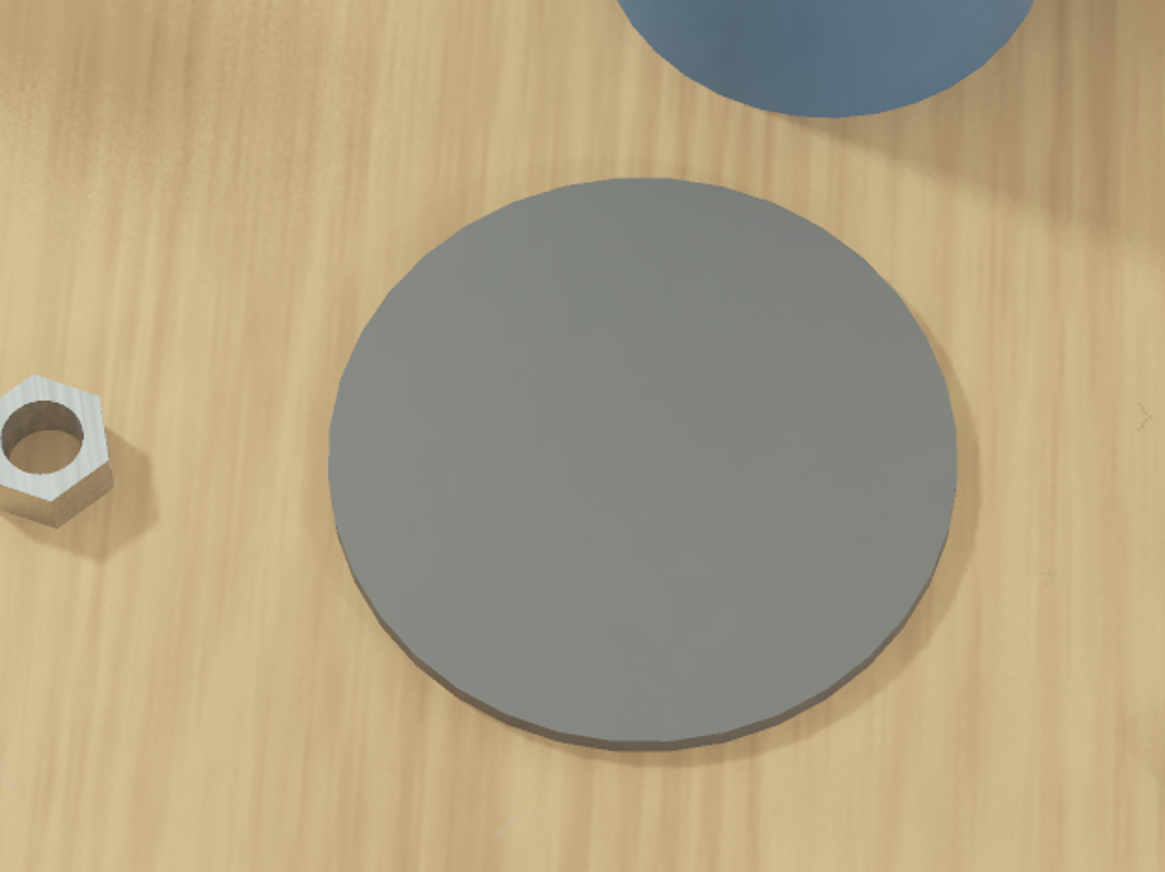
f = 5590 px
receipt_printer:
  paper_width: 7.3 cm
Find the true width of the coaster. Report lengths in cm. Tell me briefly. It measures about 9.8 cm.
